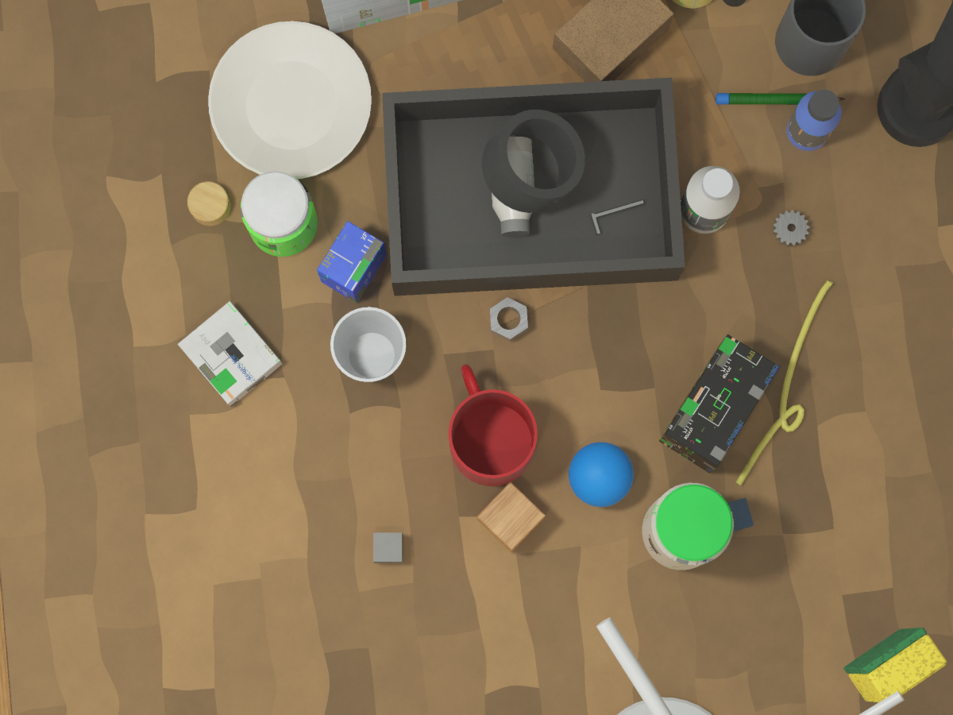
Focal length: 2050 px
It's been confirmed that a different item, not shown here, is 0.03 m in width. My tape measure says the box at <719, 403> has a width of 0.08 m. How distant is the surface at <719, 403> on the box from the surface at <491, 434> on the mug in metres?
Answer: The segment joining the surface at <491, 434> on the mug and the surface at <719, 403> on the box has a length of 0.31 m.
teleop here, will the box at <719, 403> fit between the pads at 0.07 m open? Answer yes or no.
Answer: No
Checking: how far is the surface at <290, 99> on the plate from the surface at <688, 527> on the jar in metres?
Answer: As the crow flies, the surface at <290, 99> on the plate to the surface at <688, 527> on the jar is 0.8 m.
